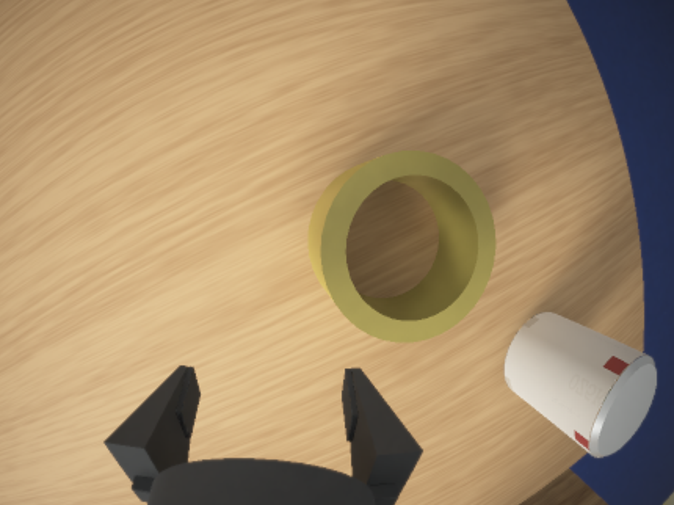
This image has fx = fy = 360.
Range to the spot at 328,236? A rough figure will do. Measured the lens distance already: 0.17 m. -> 0.17 m
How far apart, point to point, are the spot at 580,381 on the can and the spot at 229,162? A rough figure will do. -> Approximately 0.25 m
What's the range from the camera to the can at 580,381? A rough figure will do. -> Approximately 0.18 m
